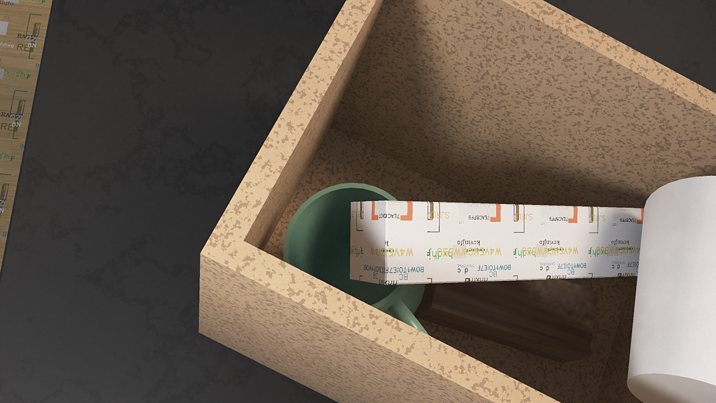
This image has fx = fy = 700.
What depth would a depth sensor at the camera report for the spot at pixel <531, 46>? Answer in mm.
378 mm
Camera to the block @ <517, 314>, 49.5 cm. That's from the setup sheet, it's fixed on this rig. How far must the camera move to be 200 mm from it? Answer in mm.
295 mm
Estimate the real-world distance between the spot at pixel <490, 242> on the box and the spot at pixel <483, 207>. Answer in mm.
18 mm
